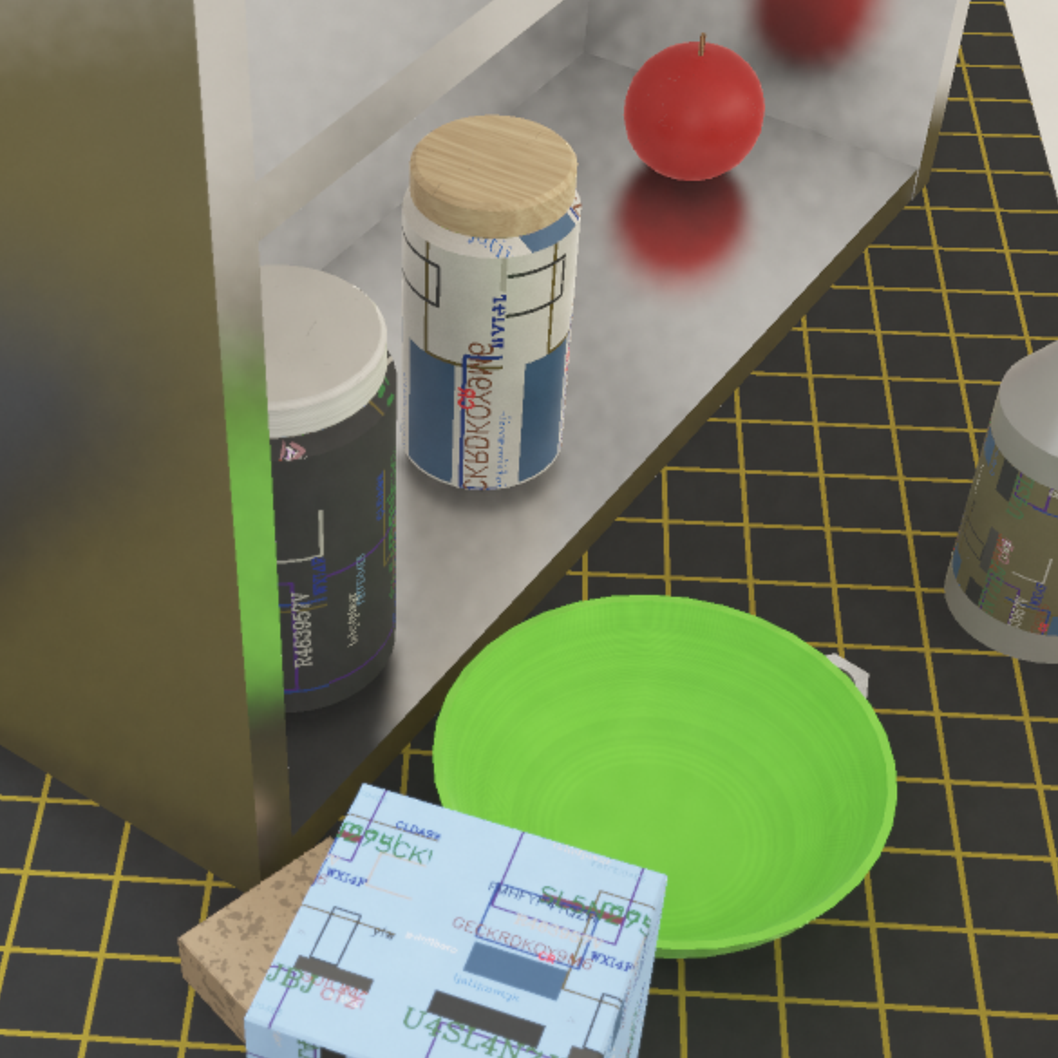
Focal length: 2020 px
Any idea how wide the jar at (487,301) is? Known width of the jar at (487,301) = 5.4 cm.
From what you told me, 5.4 cm.
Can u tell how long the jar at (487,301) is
12.3 cm.
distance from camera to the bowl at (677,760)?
Depth: 62.3 cm.
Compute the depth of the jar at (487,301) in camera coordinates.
It's 62.8 cm away.
